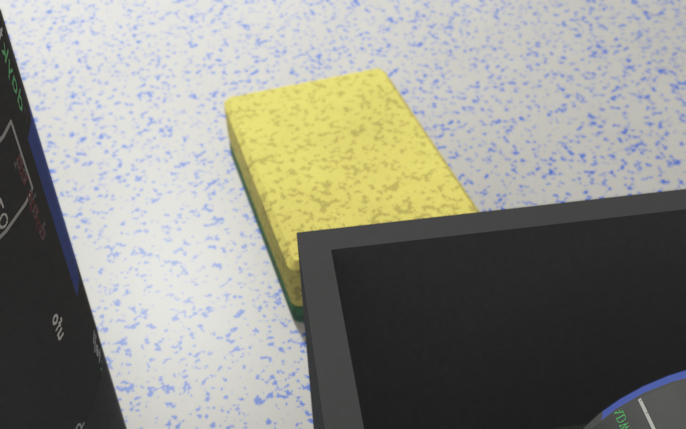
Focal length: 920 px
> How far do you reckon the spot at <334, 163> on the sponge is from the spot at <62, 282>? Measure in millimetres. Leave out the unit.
126
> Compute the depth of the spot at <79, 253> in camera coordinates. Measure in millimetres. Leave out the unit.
303
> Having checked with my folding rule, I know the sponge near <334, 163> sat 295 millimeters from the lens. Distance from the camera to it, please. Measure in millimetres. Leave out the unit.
295
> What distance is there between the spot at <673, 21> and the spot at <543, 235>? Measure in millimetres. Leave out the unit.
254
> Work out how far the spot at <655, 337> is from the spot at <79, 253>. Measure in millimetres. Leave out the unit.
183
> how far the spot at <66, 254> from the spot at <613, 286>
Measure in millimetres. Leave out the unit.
120
